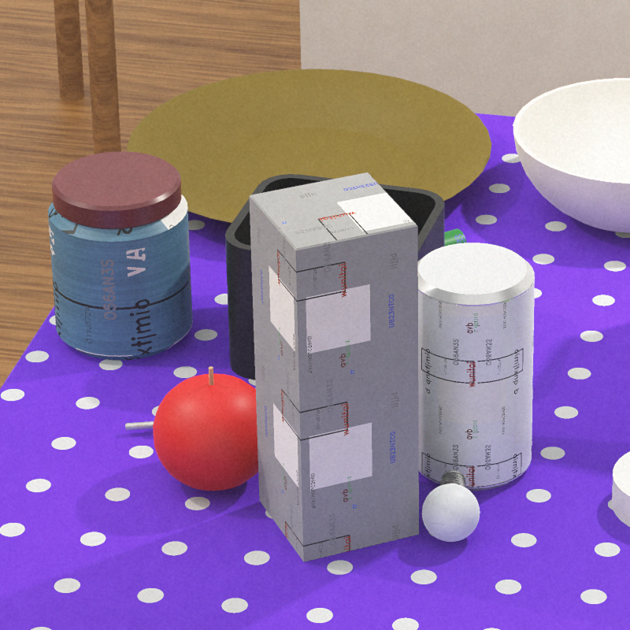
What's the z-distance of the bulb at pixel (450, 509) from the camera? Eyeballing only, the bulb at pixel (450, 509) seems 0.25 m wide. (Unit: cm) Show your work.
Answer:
Physical size ≈ 2.9 cm
Edge pixels: (424, 521), (473, 495)
Size in the image = √((473 − 424)² + (521 − 495)²) = 55 px
Focal length ≈ 3110 px
Distance from the camera = focal length × physical size ÷ size in the image = 3110 × 2.9 ÷ 55 = 164.0 cm
